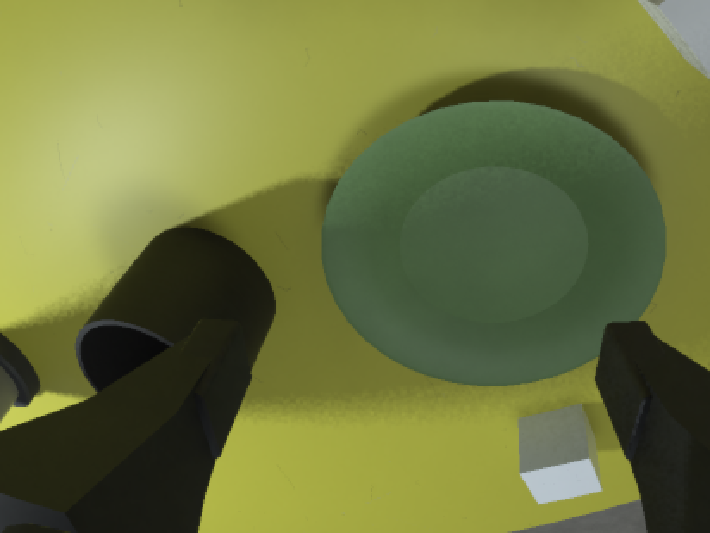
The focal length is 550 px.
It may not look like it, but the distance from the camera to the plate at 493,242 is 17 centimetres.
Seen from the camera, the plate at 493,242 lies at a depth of 17 centimetres.
